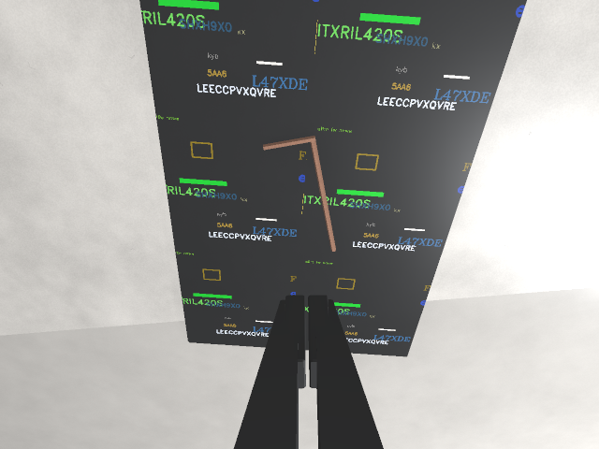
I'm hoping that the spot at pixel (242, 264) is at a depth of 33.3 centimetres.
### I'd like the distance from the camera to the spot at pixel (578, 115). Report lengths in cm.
approx. 20.9 centimetres

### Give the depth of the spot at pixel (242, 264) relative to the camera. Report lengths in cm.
approx. 25.7 centimetres

